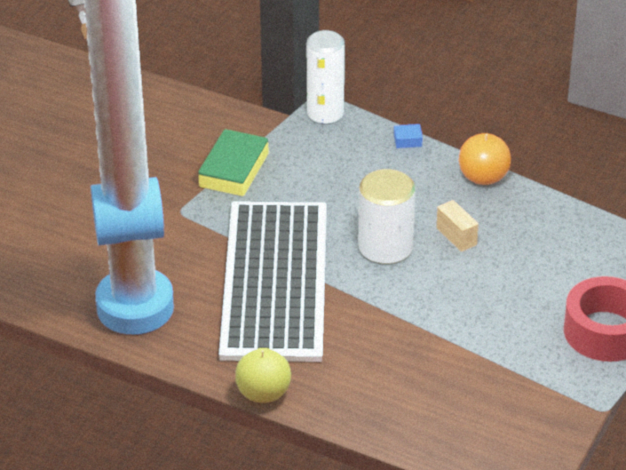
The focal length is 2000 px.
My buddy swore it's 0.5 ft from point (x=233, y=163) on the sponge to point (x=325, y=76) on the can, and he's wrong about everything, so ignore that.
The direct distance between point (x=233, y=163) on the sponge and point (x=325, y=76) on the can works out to 0.6 ft.
